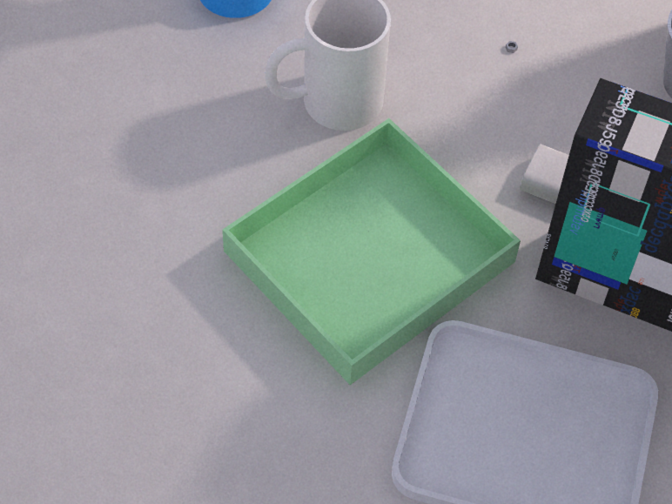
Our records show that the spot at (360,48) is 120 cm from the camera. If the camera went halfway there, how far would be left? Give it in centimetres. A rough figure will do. 60
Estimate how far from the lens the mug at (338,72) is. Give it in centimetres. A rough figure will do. 122
